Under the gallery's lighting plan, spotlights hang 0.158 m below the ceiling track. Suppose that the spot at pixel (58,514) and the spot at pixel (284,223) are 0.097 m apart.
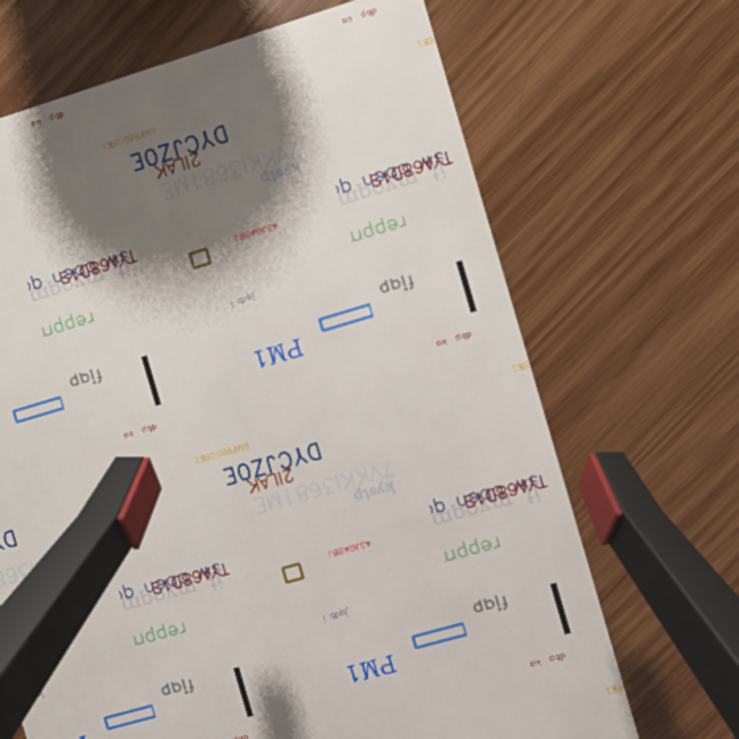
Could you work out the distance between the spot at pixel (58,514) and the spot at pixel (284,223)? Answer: 0.097 m
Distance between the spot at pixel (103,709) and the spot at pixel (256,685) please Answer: 0.042 m
